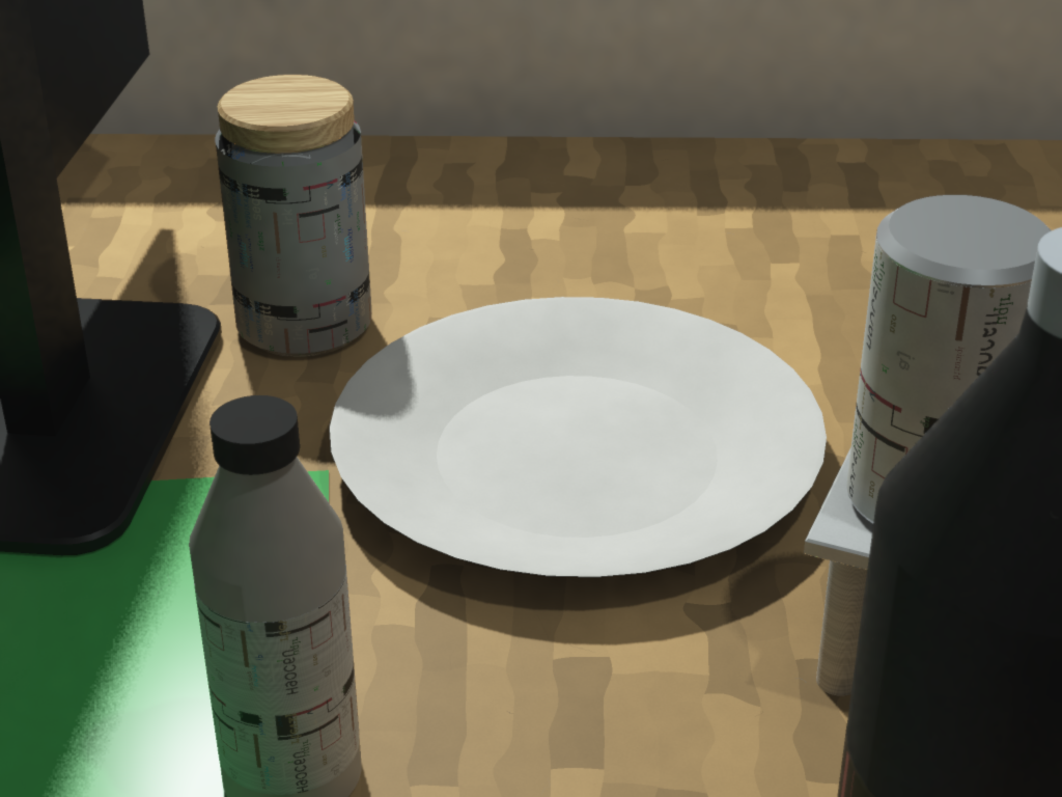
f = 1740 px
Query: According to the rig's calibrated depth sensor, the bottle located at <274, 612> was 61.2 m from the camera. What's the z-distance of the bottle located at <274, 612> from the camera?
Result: It looks closer to 61.2 cm, so I'd double-check that 61.2 m.
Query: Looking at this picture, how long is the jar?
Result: 15.1 cm.
